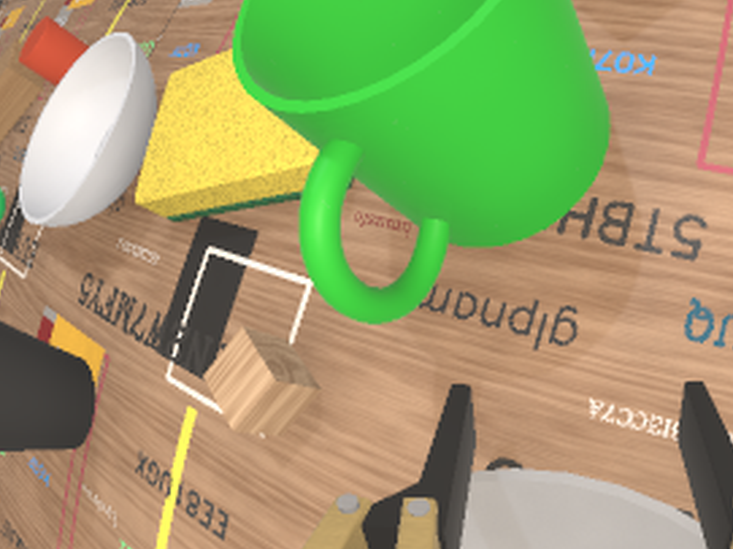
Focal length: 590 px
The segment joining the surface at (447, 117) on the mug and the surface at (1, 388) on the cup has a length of 23.9 cm.
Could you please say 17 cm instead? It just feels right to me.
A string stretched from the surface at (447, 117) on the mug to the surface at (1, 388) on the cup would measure 23.9 cm.
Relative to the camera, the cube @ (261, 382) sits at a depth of 19.8 cm.
